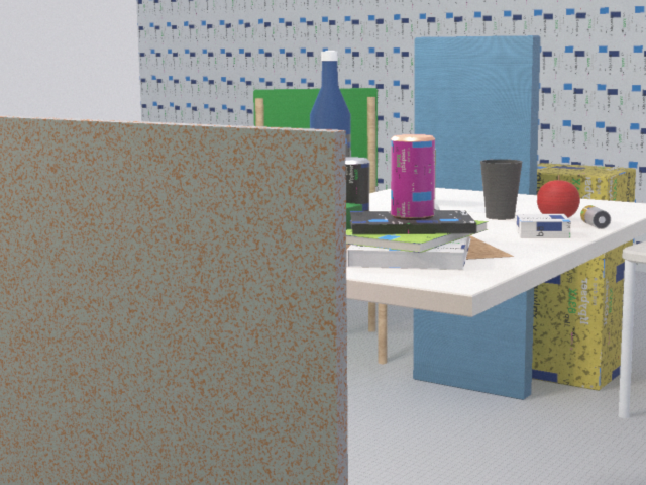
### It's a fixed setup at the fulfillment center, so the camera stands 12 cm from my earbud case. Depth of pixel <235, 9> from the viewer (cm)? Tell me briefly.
I'd say 616.6 cm.

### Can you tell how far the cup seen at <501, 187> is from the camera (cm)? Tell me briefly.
It's roughly 189.1 cm from the lens.

